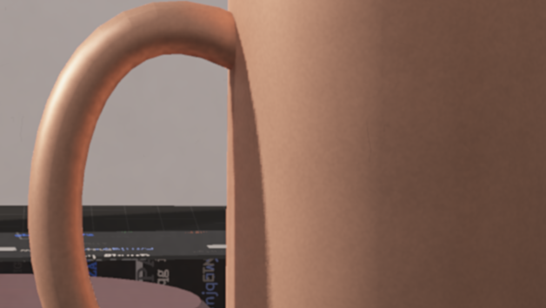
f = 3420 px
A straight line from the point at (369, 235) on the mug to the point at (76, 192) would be 5.6 cm long.
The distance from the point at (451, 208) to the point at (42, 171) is 7.5 cm.
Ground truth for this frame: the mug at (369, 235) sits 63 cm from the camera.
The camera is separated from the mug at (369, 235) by 63 cm.
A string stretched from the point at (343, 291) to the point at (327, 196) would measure 1.8 cm.
